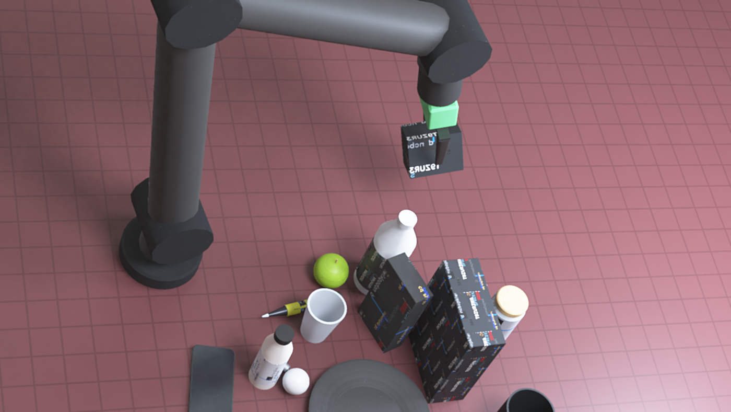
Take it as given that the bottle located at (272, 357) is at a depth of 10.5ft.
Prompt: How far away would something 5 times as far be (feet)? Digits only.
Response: 52.5

